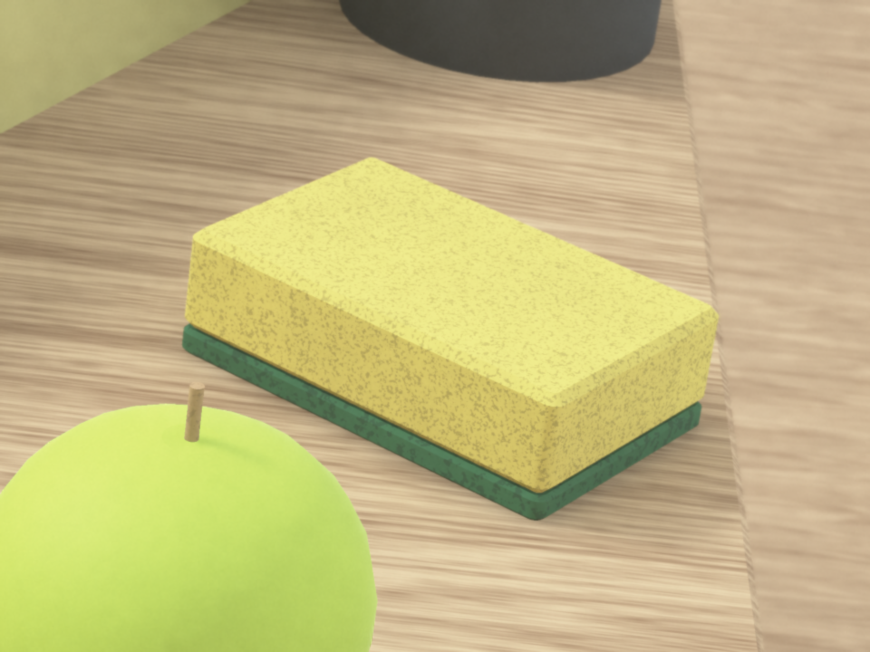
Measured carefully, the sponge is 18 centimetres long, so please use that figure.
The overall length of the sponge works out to 18 centimetres.
